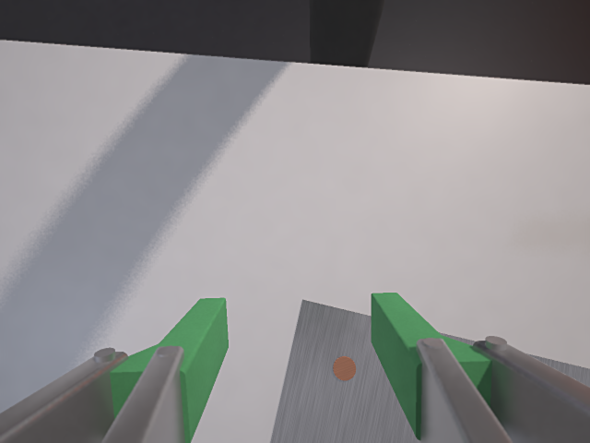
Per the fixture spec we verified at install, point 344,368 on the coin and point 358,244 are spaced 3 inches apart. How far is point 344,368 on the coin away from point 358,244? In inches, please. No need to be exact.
I get 3 inches.
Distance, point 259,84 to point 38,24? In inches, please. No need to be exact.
37 inches
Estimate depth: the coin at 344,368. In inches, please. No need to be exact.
That's 8 inches.
